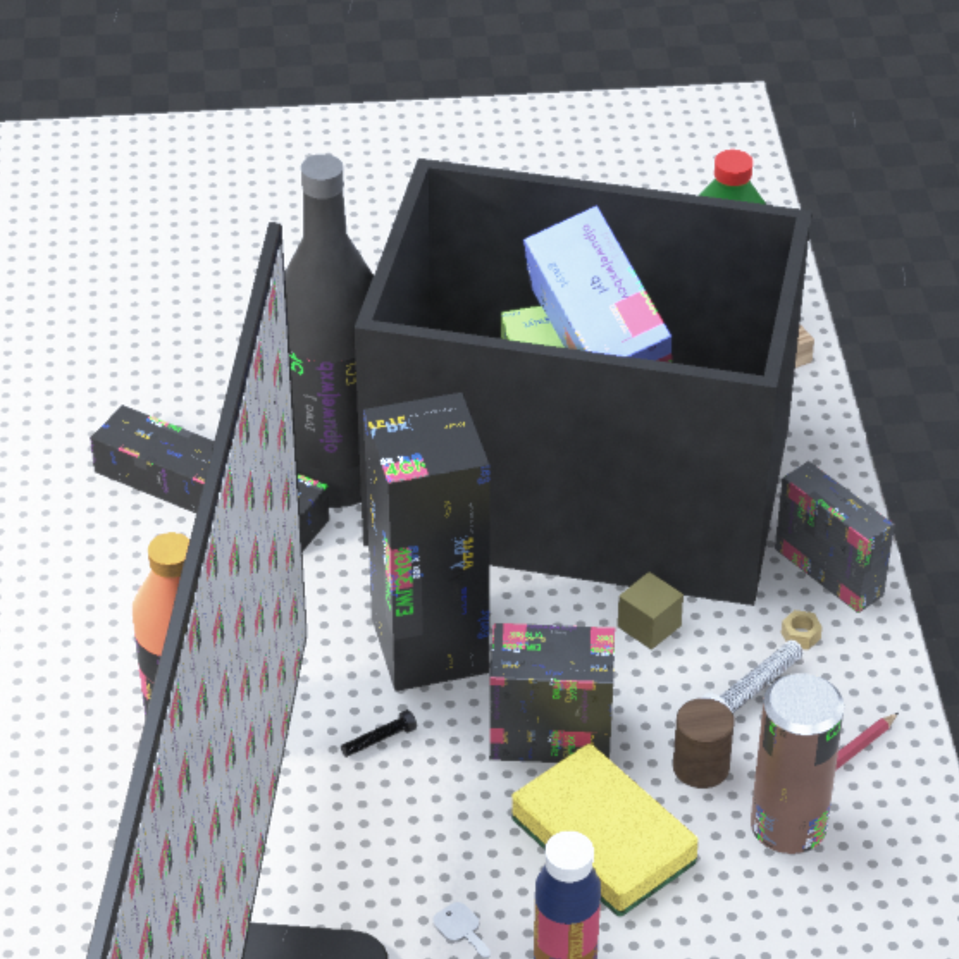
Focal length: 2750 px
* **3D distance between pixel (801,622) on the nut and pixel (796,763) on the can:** 23 centimetres
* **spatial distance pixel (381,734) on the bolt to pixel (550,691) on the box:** 14 centimetres
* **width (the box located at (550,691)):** 8 centimetres
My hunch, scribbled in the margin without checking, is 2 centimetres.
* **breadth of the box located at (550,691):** 8 centimetres
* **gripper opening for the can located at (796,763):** 5 centimetres
